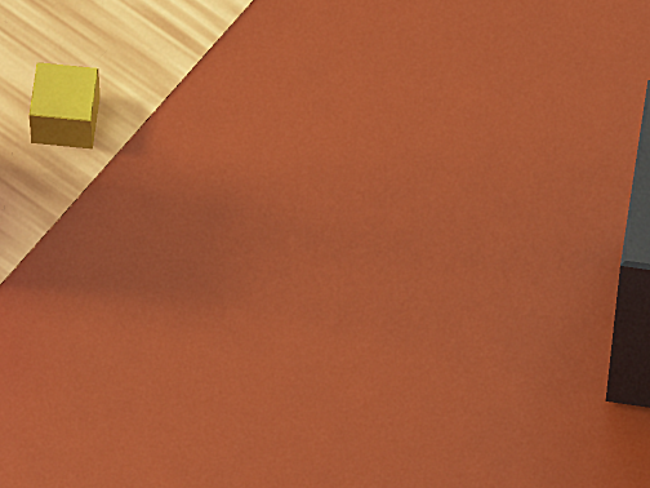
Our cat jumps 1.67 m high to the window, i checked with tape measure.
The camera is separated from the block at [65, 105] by 2.91 m.
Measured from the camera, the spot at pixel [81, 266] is 2.91 m away.
